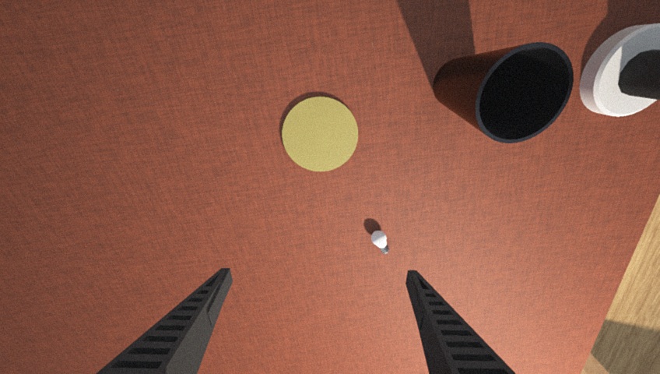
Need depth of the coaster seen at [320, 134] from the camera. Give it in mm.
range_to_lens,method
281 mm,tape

281 mm

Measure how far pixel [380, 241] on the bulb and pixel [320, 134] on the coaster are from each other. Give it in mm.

~145 mm

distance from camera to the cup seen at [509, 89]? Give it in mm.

~228 mm

